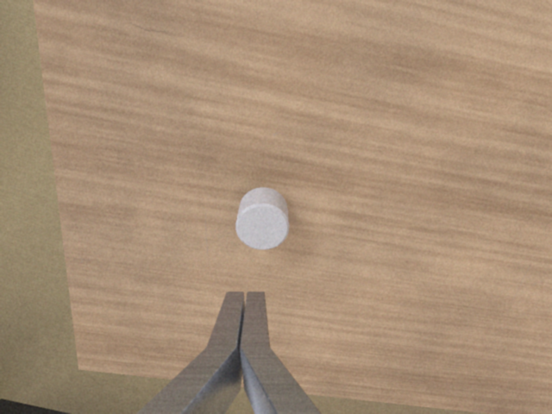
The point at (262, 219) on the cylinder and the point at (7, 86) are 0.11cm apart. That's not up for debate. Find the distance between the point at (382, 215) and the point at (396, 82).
7cm
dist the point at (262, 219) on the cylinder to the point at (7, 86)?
0.11cm can't be right. It looks like about 14cm.
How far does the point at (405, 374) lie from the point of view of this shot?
25cm
